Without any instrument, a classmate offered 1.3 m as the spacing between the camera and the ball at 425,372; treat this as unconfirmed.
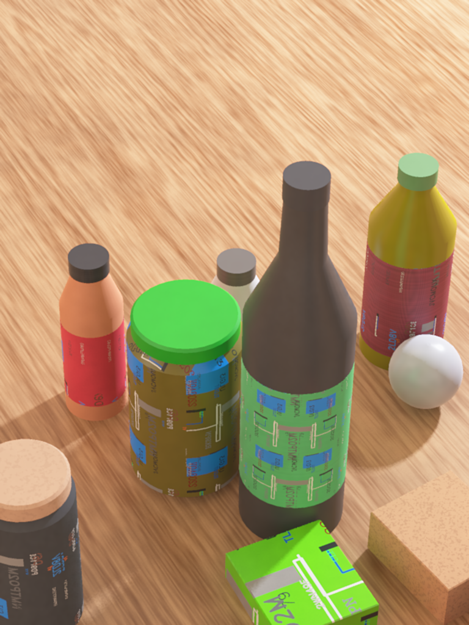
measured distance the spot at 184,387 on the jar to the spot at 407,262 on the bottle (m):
0.22
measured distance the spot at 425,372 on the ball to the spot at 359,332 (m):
0.12
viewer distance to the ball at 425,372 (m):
1.32
